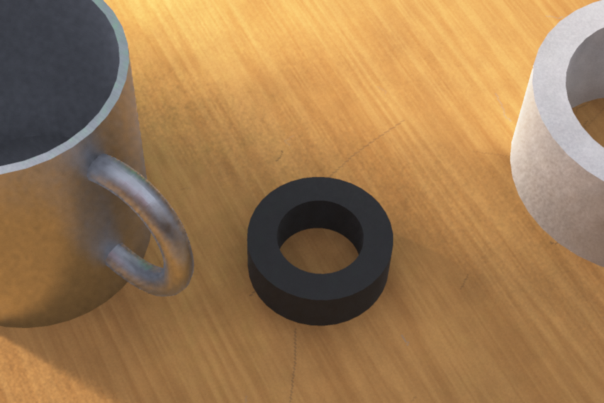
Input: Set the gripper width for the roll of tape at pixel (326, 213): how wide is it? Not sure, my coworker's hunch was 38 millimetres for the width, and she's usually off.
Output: approx. 52 millimetres
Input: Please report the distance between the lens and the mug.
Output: approx. 373 millimetres
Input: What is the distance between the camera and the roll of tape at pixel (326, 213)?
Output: approx. 451 millimetres
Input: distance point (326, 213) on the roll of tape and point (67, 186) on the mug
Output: approx. 114 millimetres
